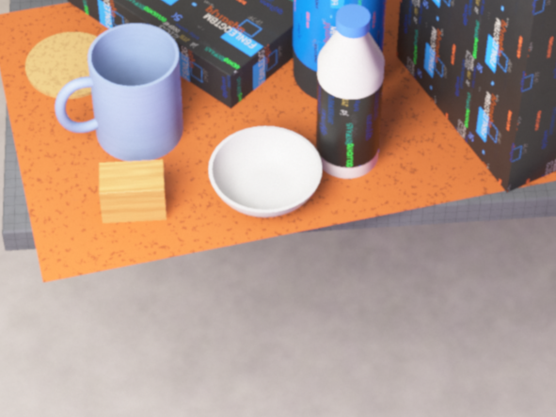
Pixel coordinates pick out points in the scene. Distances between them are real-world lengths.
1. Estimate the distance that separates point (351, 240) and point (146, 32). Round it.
That's roughly 0.9 m.
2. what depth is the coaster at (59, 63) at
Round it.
It's about 1.7 m away.
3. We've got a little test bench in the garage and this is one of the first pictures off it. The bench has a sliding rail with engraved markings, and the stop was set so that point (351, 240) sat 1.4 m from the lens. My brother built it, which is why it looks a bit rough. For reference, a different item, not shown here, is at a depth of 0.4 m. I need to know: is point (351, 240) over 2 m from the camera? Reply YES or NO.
NO
